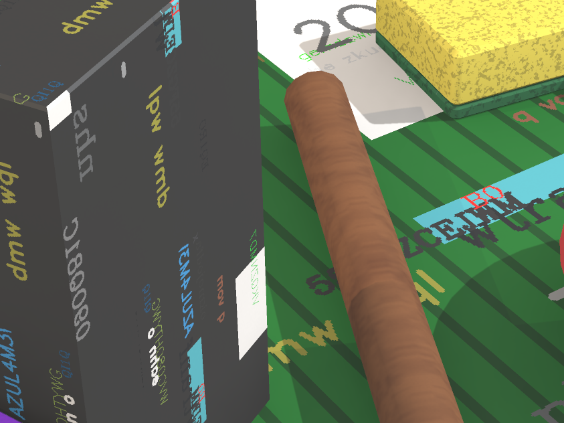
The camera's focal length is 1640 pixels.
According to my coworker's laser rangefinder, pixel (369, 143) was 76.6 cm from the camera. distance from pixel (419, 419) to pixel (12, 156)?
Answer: 19.7 cm
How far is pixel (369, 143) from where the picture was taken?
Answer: 76.6 cm
